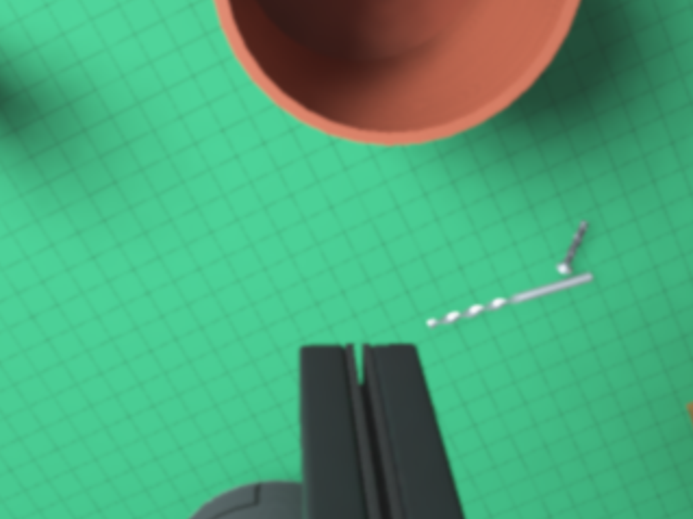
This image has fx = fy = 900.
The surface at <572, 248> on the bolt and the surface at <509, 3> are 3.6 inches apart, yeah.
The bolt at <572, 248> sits 10.6 inches from the camera.
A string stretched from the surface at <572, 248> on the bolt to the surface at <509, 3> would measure 3.6 inches.
